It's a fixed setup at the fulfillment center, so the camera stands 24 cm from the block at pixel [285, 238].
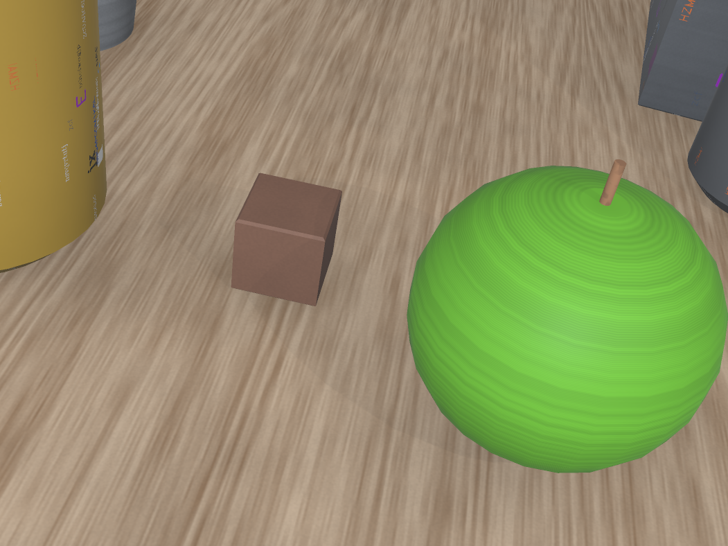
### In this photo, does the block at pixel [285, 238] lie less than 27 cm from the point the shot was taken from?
yes

